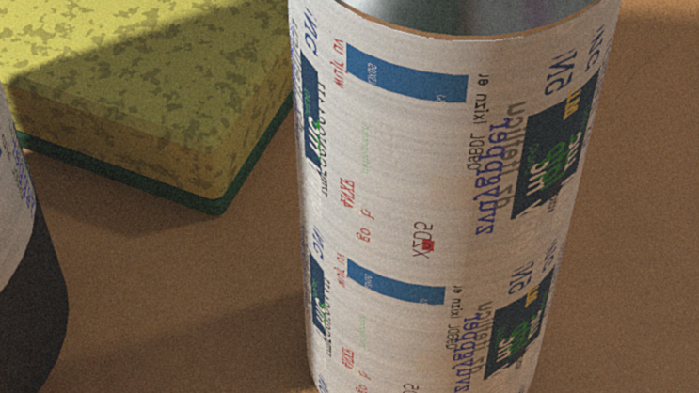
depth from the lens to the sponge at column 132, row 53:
30.9 cm.
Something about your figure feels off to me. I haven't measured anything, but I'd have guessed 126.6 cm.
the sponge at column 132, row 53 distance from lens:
30.9 cm.
